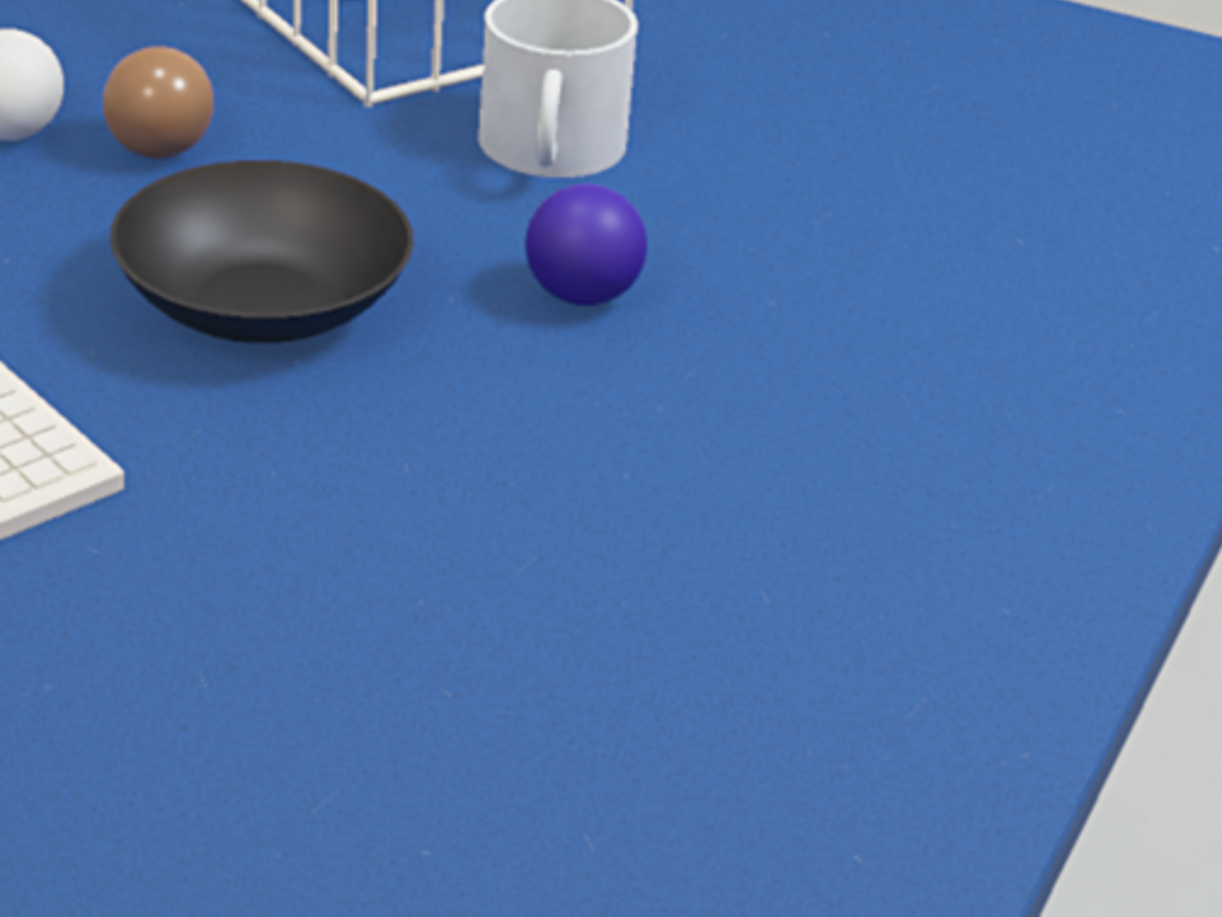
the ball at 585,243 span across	0.06 m.
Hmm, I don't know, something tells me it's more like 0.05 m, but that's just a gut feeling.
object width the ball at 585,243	0.06 m.
